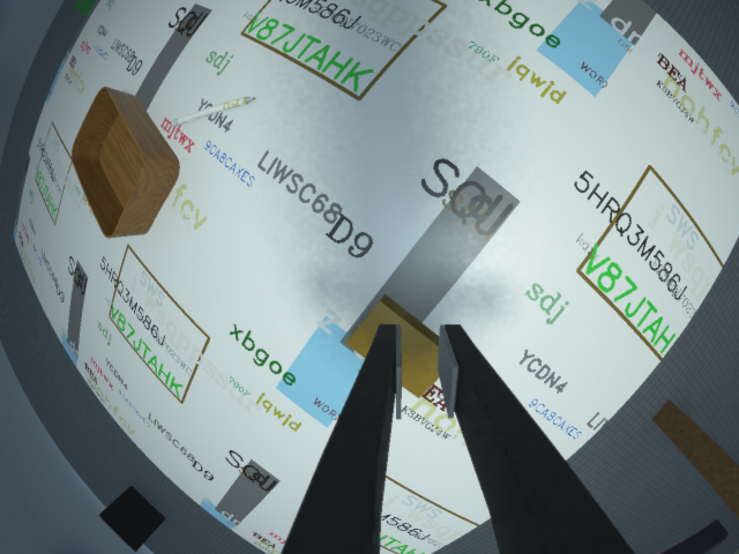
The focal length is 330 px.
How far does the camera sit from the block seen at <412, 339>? 23 cm
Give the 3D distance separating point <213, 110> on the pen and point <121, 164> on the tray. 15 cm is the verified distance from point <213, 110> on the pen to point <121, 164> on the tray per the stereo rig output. 15 cm
